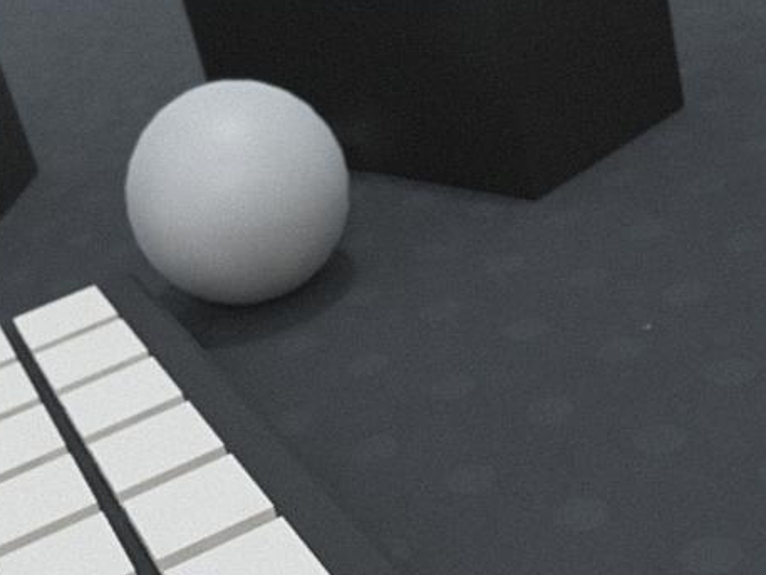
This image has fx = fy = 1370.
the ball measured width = 0.041 m.
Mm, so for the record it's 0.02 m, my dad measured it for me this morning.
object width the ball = 0.02 m.
